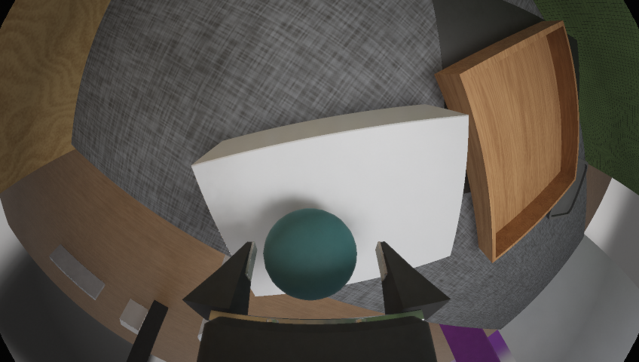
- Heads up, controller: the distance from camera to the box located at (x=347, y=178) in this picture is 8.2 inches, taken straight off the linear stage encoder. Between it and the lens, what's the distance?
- 8.2 inches
